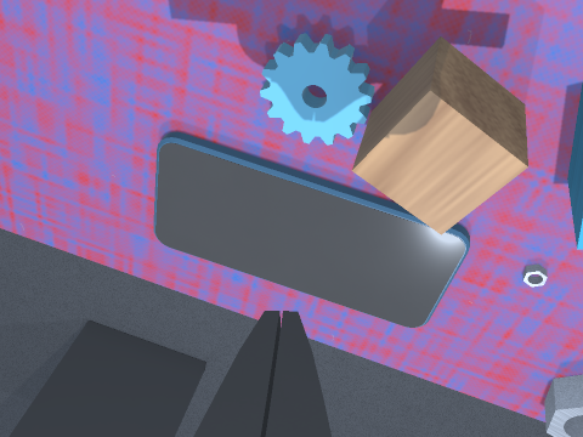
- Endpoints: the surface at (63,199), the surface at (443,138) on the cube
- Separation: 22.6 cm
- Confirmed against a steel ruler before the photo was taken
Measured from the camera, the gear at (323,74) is 23.5 cm away.
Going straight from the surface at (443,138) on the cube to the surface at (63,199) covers 22.6 cm.
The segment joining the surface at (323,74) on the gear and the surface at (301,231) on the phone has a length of 8.6 cm.
